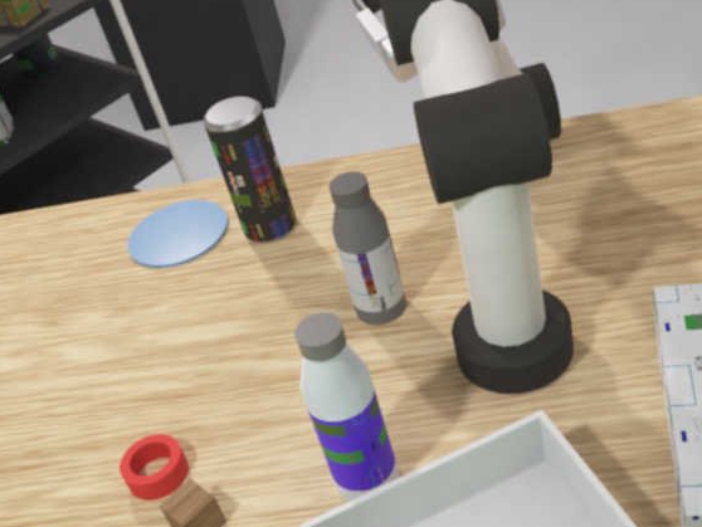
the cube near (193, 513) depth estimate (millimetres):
661
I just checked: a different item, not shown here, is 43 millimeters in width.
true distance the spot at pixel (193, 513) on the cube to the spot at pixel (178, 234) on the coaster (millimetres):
371
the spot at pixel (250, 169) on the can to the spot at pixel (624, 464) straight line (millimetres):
415
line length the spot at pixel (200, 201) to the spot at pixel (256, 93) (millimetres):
1649
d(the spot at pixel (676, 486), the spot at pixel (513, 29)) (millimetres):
2208
